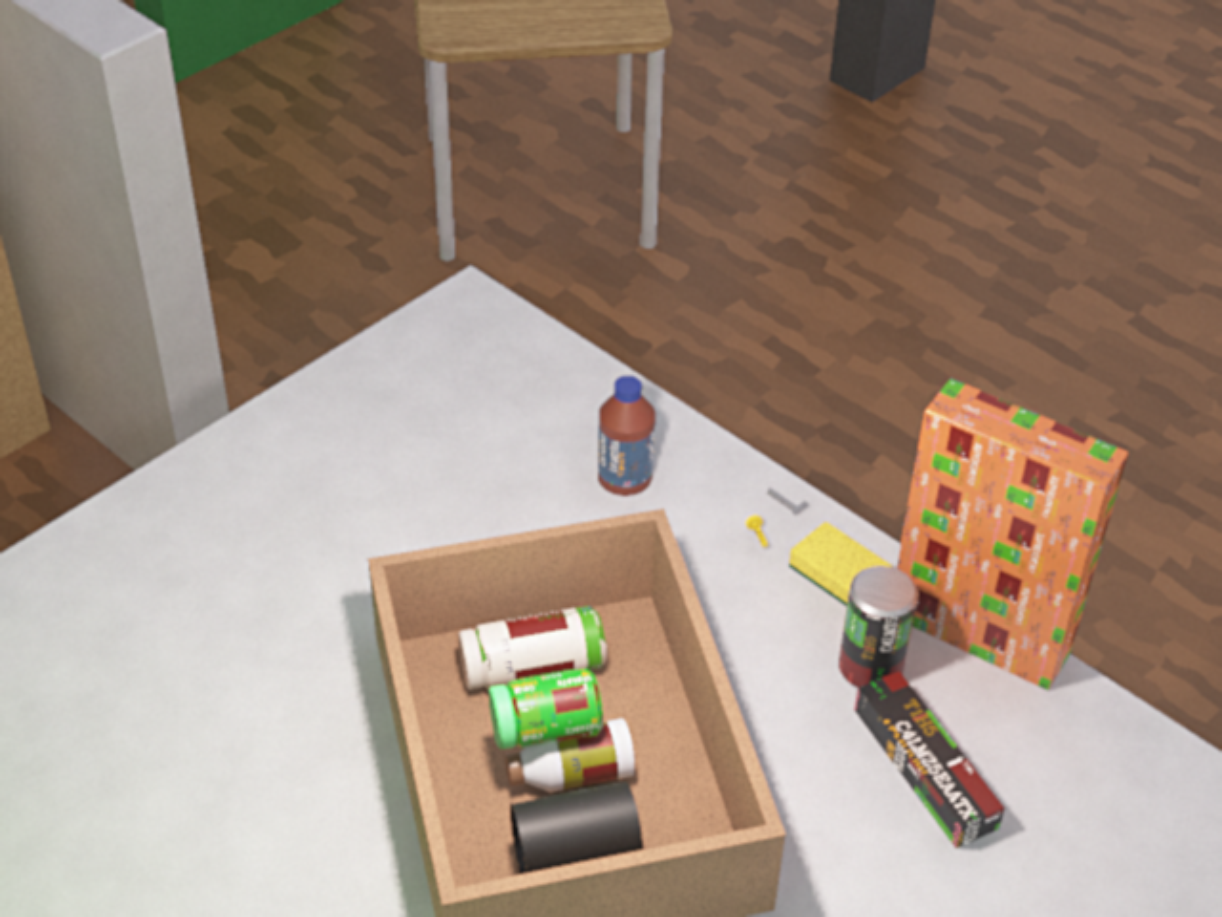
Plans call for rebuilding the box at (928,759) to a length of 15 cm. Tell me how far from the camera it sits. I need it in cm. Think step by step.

True size ≈ 18.4 cm
Edge pixels: (872, 682), (984, 834)
Size in pixels = sqrt((984 - 872)^2 + (834 - 682)^2) = 189 px
Focal length ≈ 1920 px
Distance = focal length * true size / size in pixels = 1920 * 18.4 / 189 = 186.9 cm
